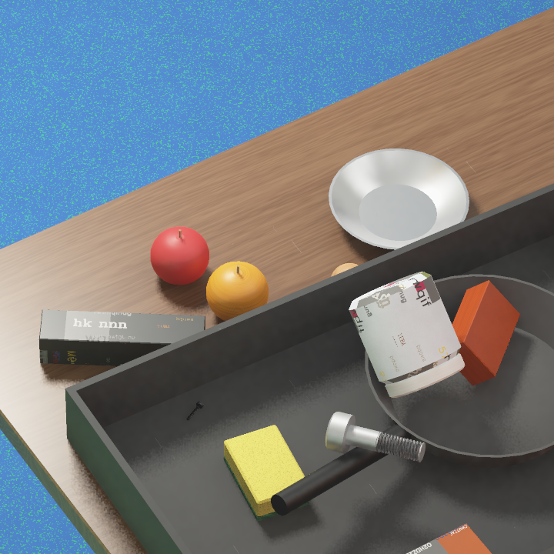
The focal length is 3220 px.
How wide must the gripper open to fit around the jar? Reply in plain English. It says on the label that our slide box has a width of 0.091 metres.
Width-wise, the jar comes in at 0.09 metres.

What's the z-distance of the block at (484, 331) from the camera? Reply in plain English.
The camera is separated from the block at (484, 331) by 3.21 metres.

